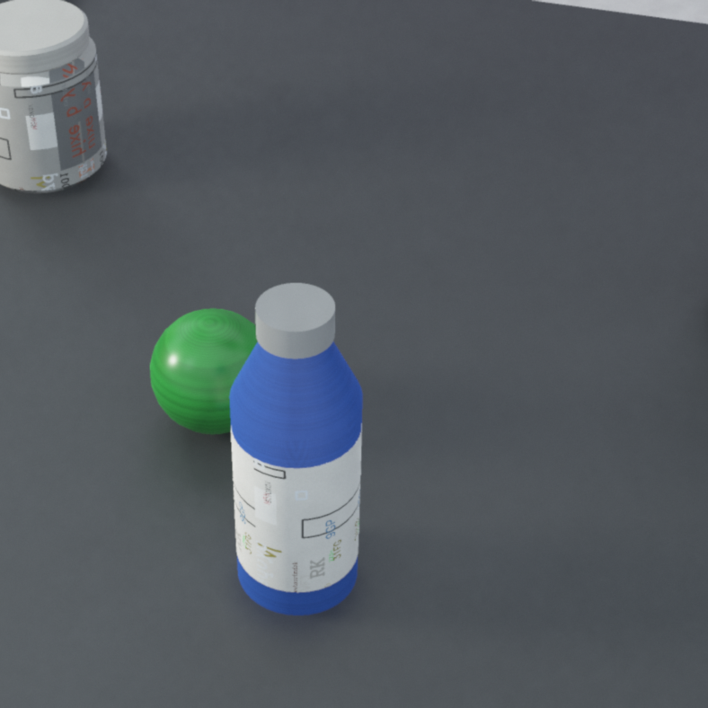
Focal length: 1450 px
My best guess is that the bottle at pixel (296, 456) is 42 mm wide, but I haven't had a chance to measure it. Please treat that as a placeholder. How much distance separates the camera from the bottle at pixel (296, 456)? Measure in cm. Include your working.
True span ≈ 5.1 cm
Edge pixels: (232, 449), (360, 449)
Apparent span = 360 - 232 = 128 px
Distance = focal length × true span / apparent span = 1450 × 5.1 / 128 = 57.8 cm
